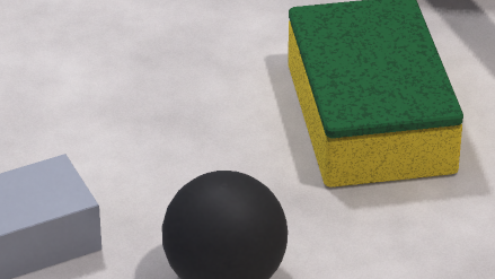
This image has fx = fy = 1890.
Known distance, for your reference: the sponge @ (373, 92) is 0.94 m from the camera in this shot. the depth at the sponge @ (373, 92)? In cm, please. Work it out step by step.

Depth = 94.0 cm (as stated)
No estimate is needed, so the answer is 94.0 cm.
